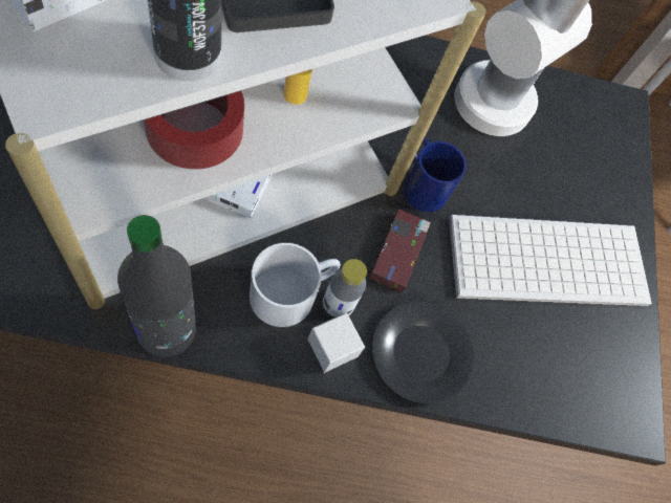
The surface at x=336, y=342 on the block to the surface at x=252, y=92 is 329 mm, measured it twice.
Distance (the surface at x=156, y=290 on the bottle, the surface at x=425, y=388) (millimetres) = 396
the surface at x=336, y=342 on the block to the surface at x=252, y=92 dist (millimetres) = 329
